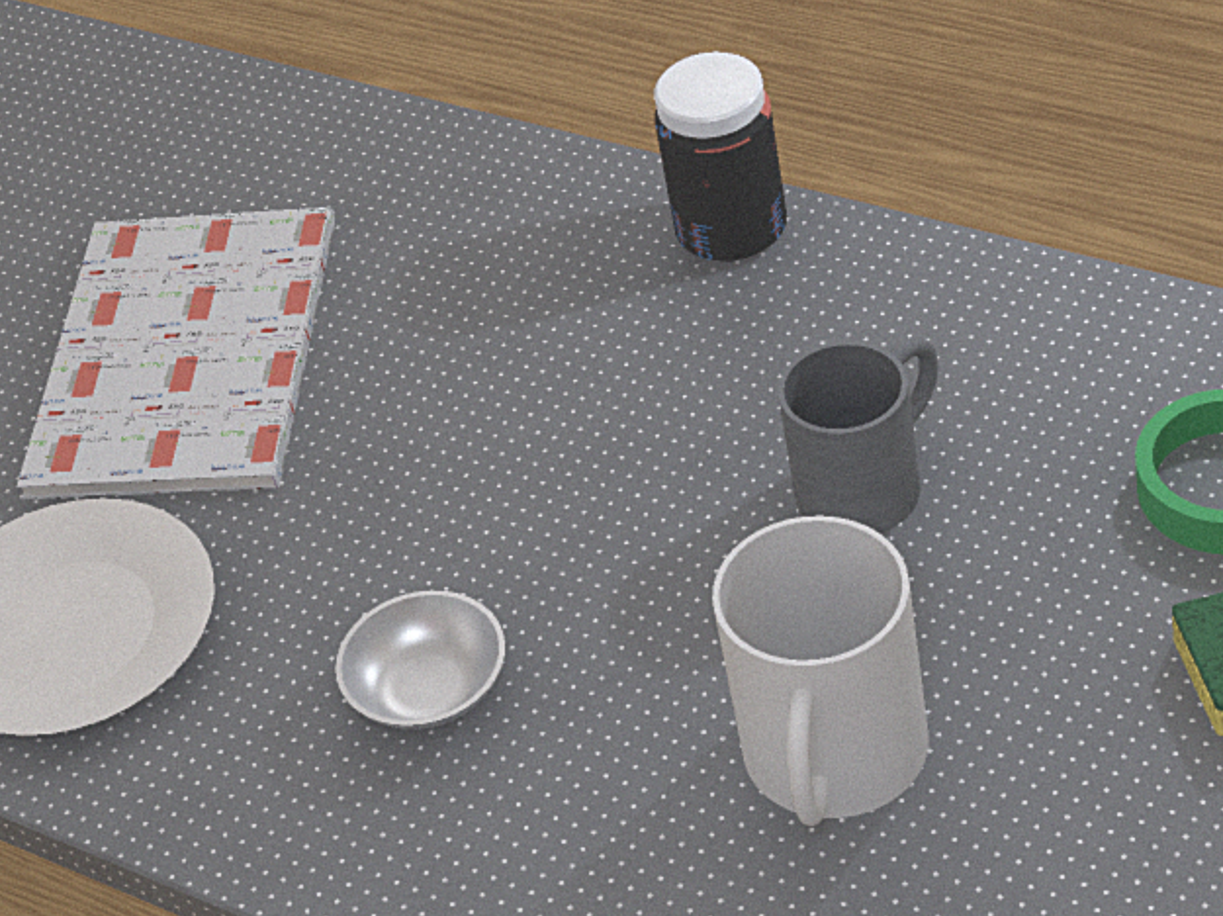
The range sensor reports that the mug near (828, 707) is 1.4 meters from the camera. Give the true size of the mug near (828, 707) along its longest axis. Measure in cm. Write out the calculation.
Depth ≈ 140.0 cm (given)
Edges: (797, 519), (854, 815)
Span in the image = √((854 - 797)² + (815 - 519)²) = 301 px
Focal length ≈ 2940 px
Physical span = depth · span in the image / focal length = 140.0 · 301 / 2940 = 14.3 cm
